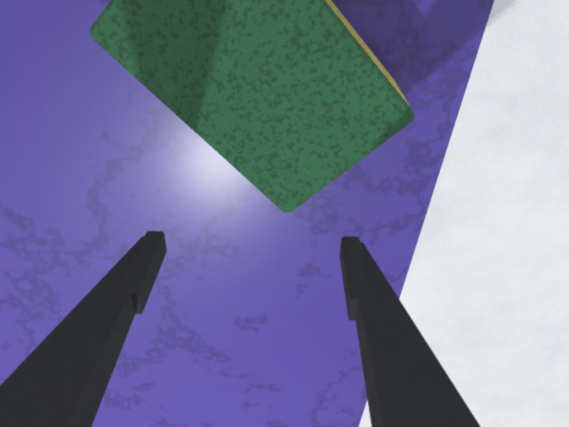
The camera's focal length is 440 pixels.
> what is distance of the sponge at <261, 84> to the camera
14.7 centimeters
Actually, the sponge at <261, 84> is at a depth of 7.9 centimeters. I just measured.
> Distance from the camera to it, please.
7.9 centimeters
